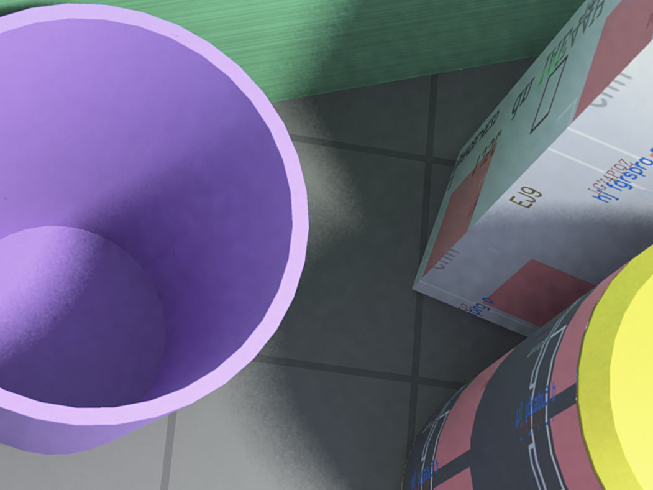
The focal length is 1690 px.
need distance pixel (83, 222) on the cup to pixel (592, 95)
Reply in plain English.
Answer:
The distance from pixel (83, 222) on the cup to pixel (592, 95) is 137 mm.
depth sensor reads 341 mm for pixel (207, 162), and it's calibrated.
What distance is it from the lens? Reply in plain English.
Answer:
Along the camera's viewing axis, pixel (207, 162) is 341 mm out.
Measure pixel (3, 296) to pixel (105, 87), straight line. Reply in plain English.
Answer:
Taking depth into account, pixel (3, 296) and pixel (105, 87) are 71 mm apart.
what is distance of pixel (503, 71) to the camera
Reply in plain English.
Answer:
In camera coordinates, pixel (503, 71) has a depth of 434 mm.
